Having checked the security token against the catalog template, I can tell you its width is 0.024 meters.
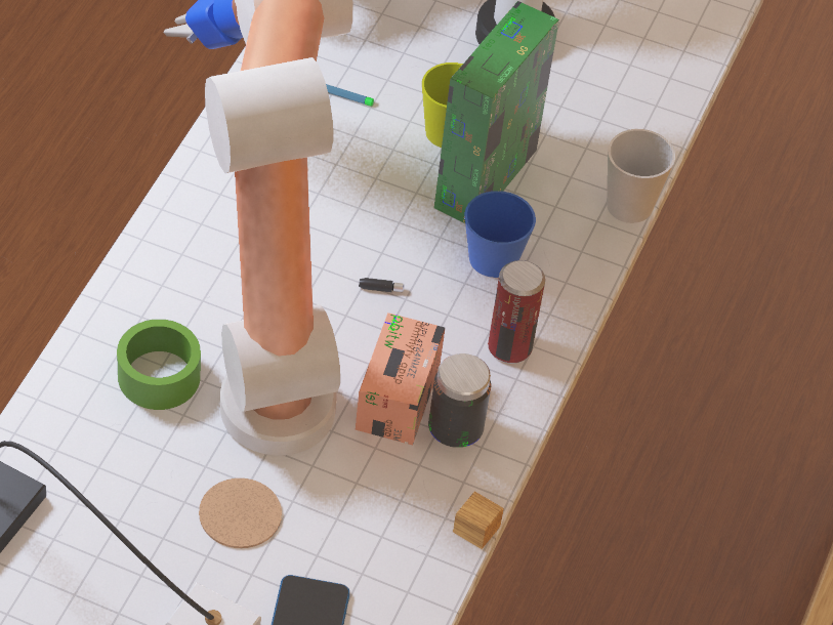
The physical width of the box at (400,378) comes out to 0.08 meters.
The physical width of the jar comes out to 0.06 meters.
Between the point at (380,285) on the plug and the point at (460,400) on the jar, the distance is 0.26 meters.
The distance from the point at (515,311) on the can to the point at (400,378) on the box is 0.16 meters.
